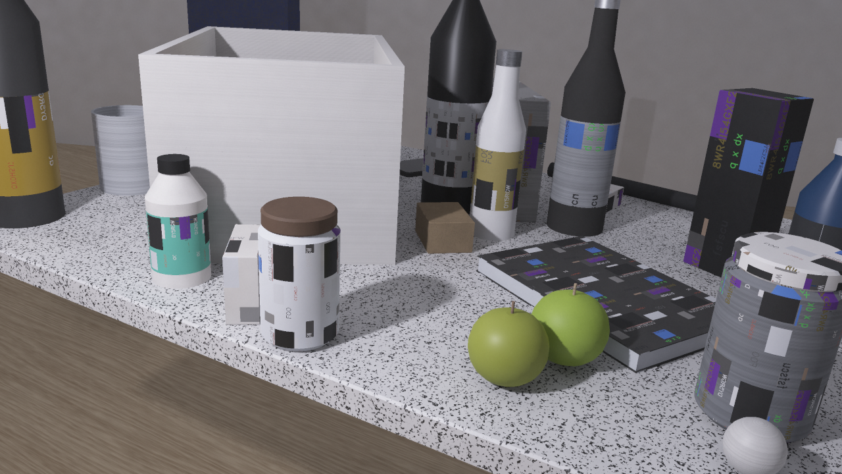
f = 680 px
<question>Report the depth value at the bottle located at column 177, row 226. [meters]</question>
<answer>Roughly 0.657 m.</answer>
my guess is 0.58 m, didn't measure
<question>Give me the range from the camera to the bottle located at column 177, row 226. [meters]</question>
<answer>Roughly 0.657 m.</answer>
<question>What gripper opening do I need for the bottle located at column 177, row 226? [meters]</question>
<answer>Roughly 0.057 m.</answer>
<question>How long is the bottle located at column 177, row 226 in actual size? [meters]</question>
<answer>Roughly 0.133 m.</answer>
